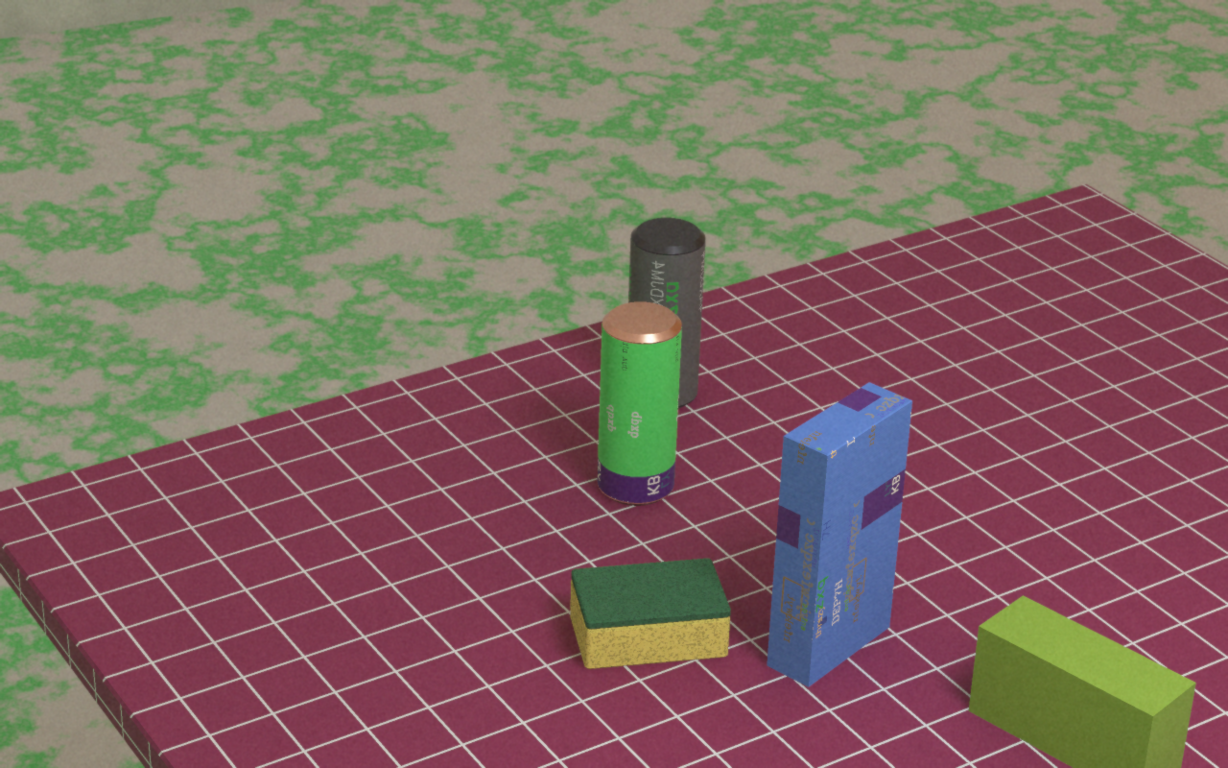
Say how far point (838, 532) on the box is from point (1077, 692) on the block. 0.17 m
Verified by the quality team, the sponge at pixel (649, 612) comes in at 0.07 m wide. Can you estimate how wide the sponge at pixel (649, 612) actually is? 0.07 m
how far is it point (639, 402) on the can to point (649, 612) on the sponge 0.19 m
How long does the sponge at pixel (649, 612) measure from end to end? 0.11 m
